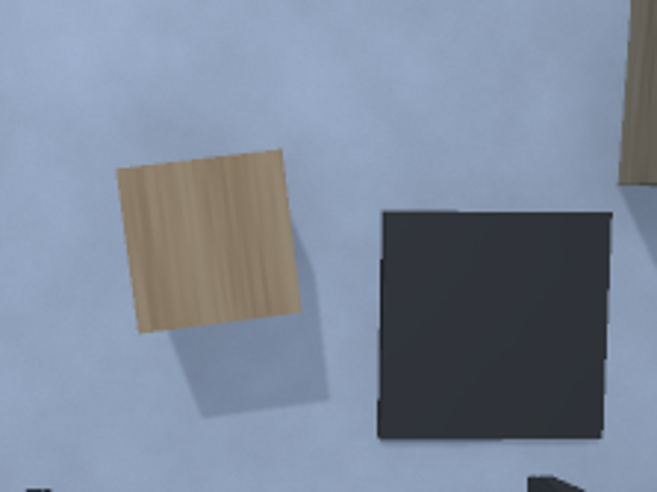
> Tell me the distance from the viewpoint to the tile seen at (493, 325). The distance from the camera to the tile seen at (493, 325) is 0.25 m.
It's 0.25 m, as stated.
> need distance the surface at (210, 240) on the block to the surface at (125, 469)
I get 0.12 m.
